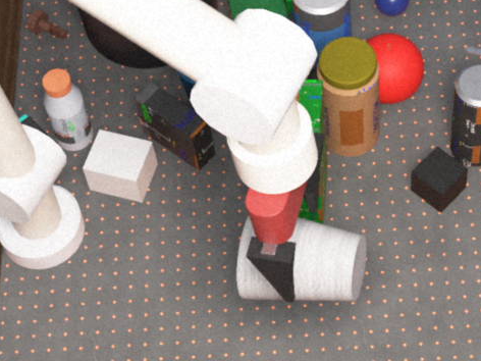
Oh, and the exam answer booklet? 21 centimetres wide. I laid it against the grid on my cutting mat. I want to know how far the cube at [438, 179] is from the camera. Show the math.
True span ~ 5.4 cm
Edges: (419, 164), (458, 194)
Span in the image = sqrt((458 - 419)**2 + (194 - 164)**2) = 49 px
Focal length ~ 1420 px
Distance = focal length * true span / span in the image = 1420 * 5.4 / 49 = 156.5 cm
